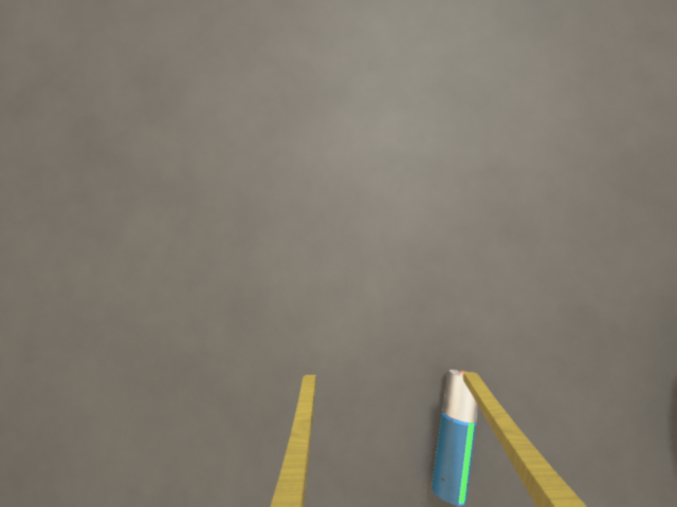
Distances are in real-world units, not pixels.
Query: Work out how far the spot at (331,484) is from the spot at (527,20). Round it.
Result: 34 cm
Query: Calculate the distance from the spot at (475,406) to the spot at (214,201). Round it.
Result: 21 cm
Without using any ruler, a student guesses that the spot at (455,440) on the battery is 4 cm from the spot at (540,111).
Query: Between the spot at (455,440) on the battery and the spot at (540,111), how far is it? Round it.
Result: 22 cm
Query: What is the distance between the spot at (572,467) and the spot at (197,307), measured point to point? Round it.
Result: 25 cm
